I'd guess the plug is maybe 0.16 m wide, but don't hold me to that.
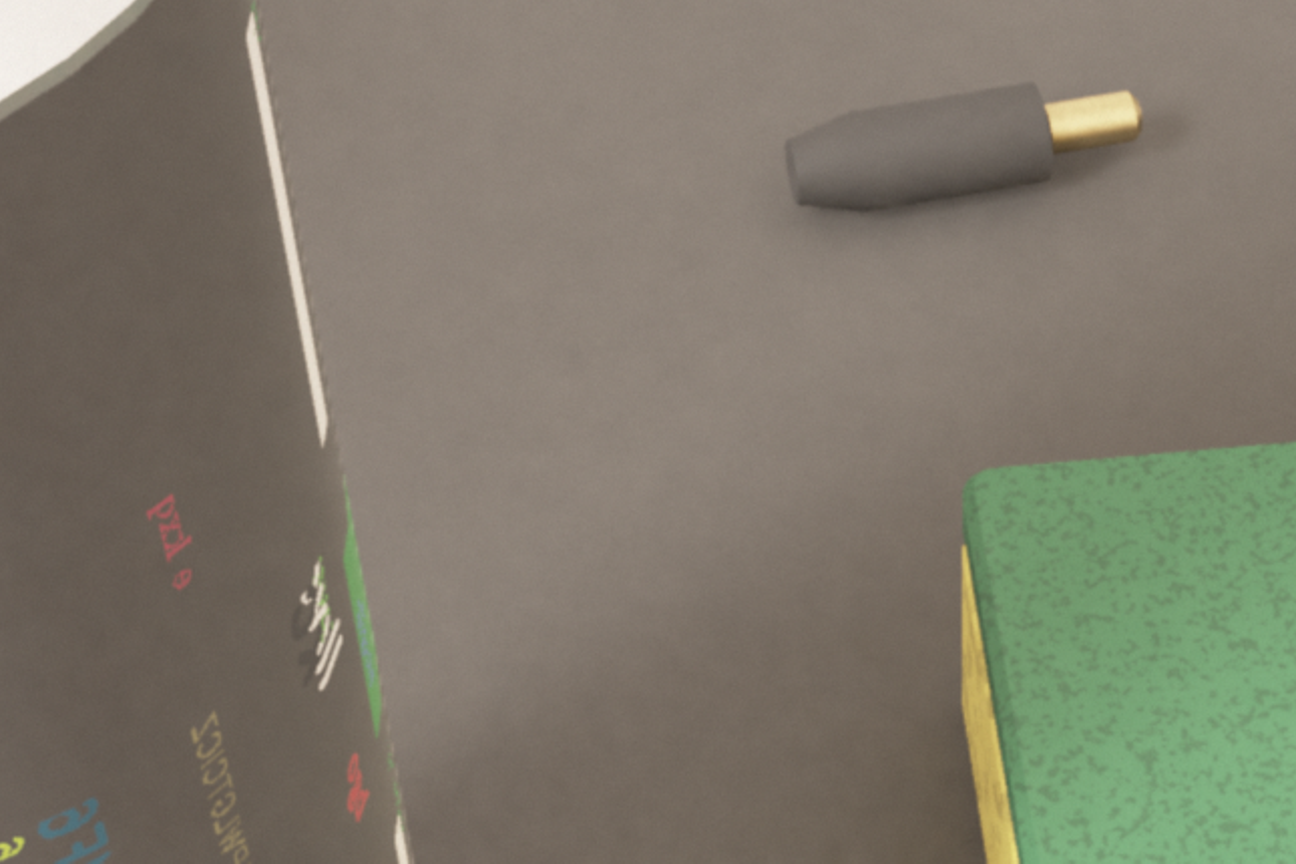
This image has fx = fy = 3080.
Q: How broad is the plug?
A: 0.011 m
